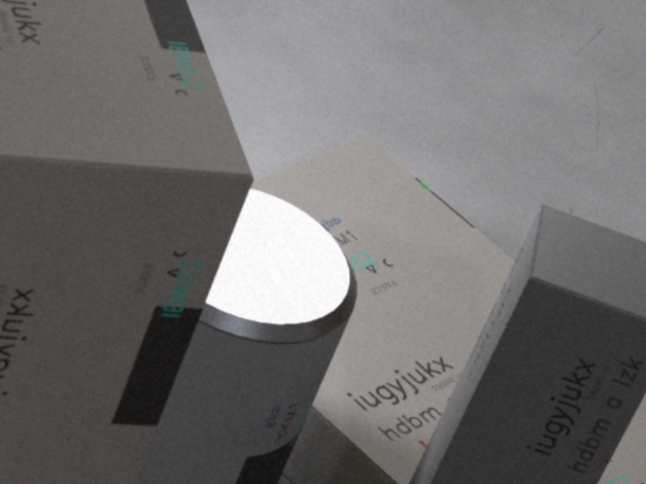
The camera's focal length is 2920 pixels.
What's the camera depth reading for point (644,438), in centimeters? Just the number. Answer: 104.4
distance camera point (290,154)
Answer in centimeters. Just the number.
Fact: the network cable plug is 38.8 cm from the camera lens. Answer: 116.8
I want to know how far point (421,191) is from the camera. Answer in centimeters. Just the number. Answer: 111.6
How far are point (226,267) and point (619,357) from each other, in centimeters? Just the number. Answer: 13.8
